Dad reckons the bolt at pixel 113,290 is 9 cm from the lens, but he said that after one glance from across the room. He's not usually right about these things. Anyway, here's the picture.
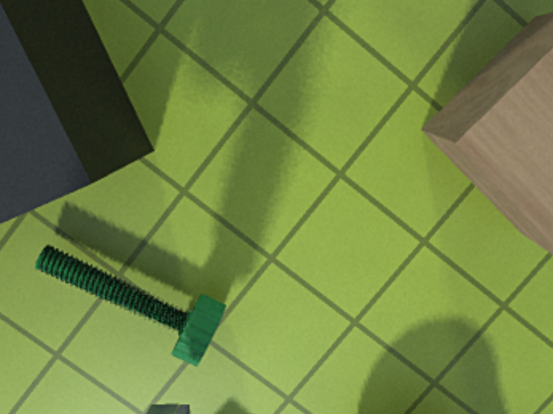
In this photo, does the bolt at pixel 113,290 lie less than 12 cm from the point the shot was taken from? no
